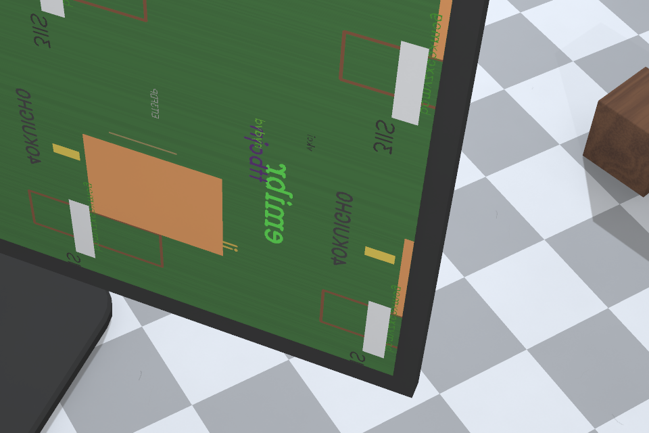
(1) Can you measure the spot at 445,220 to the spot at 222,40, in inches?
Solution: 3.8
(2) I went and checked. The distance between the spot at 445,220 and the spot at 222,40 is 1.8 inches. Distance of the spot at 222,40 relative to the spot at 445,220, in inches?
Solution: 1.8
